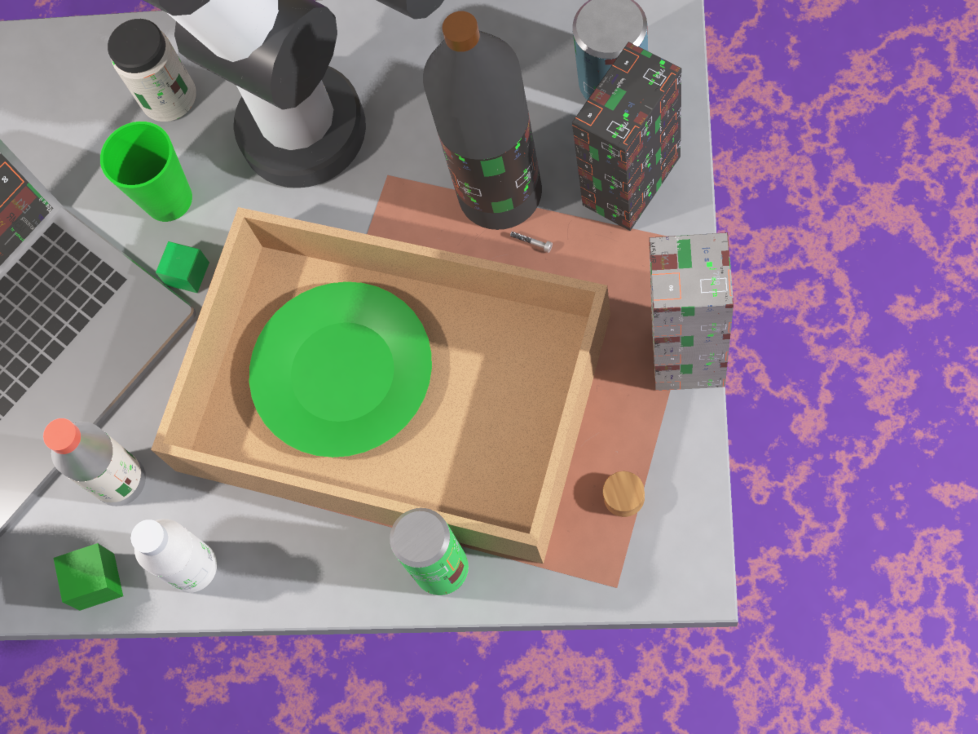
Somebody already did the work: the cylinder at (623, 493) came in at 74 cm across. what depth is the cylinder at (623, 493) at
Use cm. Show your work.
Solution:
74 cm can't be right, so I'll go by the picture.
Actual span ~ 3.8 cm
Opposite edges: (603, 494), (644, 494)
Span in the image = 644 - 603 = 41 px
Focal length ~ 1480 px
Depth = focal length * actual span / span in the image = 1480 * 3.8 / 41 = 137.2 cm
